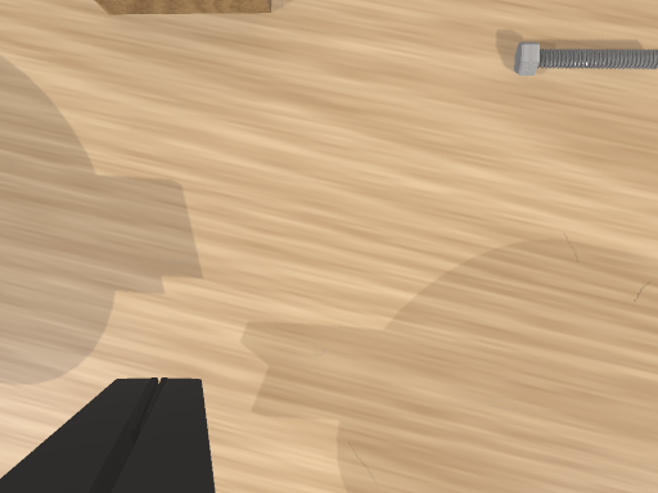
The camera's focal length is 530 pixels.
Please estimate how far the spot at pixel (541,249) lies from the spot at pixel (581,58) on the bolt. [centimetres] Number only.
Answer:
5
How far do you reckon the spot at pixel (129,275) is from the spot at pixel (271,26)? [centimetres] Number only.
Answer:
8.1
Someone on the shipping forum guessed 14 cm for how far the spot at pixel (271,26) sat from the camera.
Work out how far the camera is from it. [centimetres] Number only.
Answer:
15
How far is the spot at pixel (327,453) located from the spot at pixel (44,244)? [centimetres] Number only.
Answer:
10
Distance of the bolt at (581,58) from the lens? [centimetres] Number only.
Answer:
13.7
